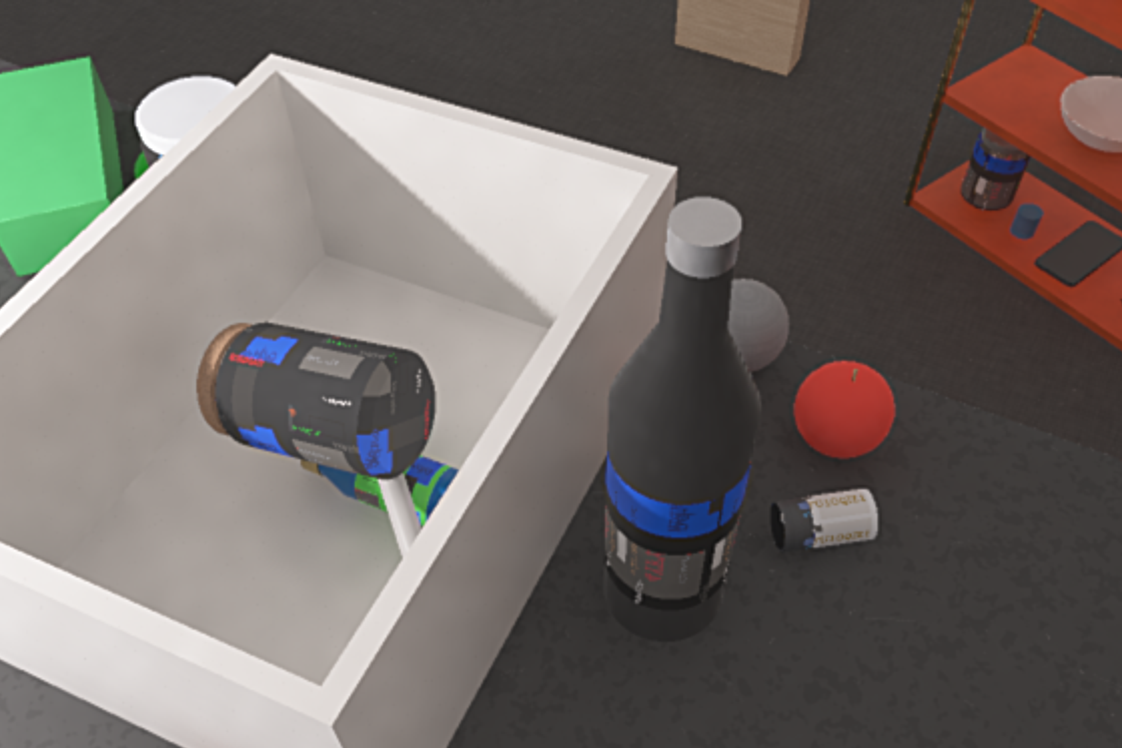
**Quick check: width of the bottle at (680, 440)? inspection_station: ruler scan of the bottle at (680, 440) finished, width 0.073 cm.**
It looks closer to 0.073 m, so I'd double-check that 0.073 cm.

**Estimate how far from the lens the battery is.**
Roughly 0.677 m.

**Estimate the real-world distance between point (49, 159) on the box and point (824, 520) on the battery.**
Roughly 0.667 m.

